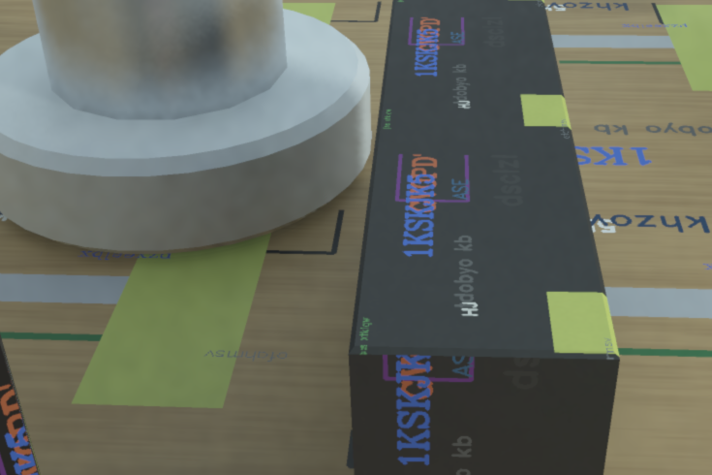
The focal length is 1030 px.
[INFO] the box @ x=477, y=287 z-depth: 15.5 centimeters
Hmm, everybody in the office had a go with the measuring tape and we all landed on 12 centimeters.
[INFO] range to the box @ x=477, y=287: 12 centimeters
